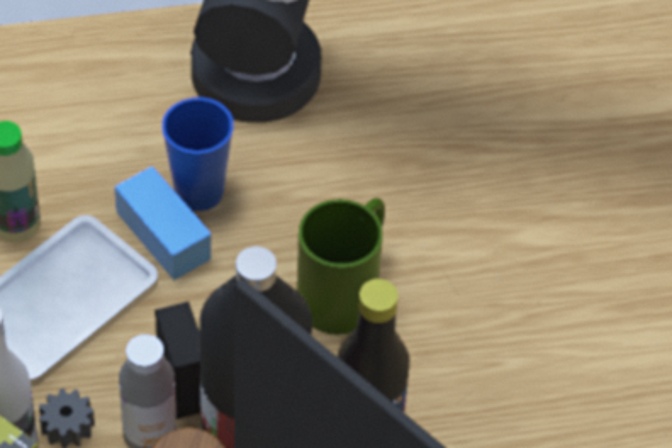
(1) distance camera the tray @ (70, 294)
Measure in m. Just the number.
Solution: 2.07
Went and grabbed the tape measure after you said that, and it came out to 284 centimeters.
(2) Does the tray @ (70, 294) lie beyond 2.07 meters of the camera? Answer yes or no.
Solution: yes
